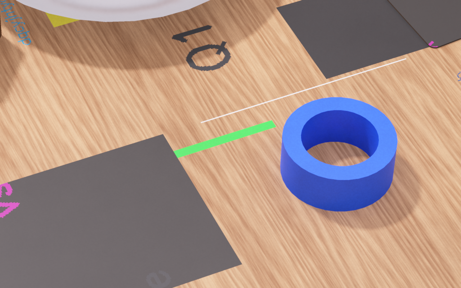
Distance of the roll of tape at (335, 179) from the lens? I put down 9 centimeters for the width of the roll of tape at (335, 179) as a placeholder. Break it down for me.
Physical size ≈ 4.6 cm
Endpoints: (281, 147), (394, 161)
Apparent size = √((394 - 281)² + (161 - 147)²) = 114 px
Focal length ≈ 1960 px
Depth = focal length × physical size / apparent size = 1960 × 4.6 / 114 = 79.1 cm
